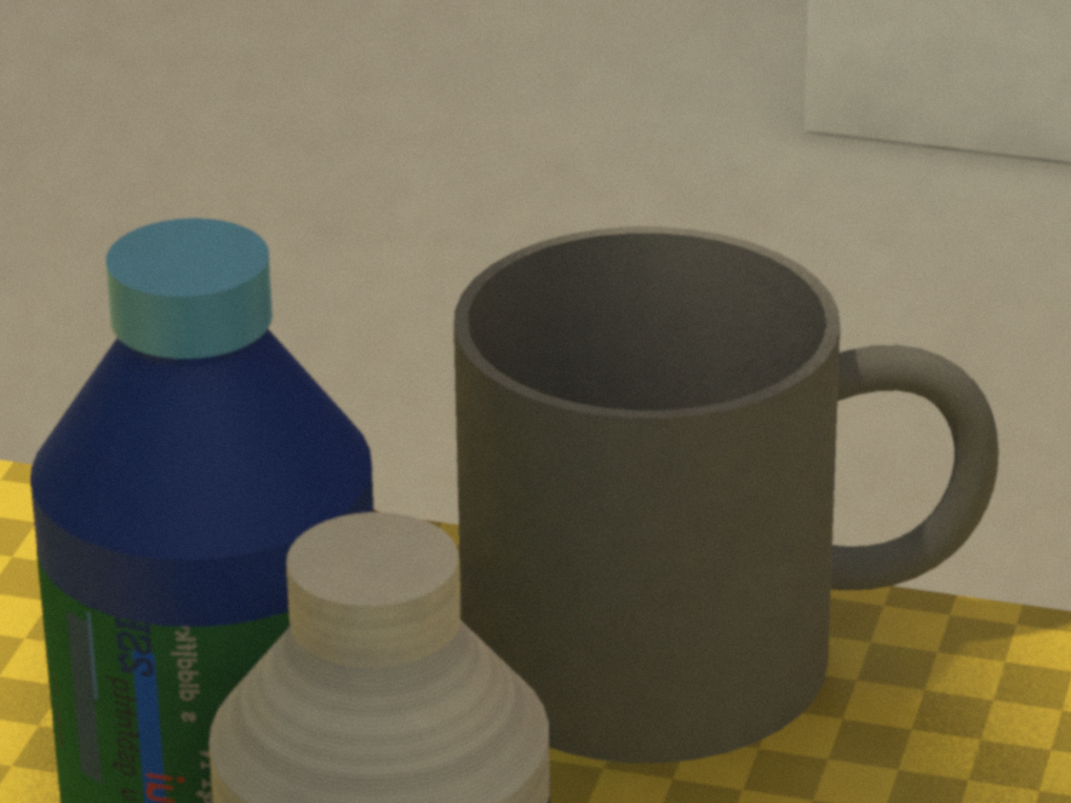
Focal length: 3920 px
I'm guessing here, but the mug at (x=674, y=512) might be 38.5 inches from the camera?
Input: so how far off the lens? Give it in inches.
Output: 31.9 inches
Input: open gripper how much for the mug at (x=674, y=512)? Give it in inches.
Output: 4.6 inches
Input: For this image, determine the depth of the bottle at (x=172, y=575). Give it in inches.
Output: 28.4 inches
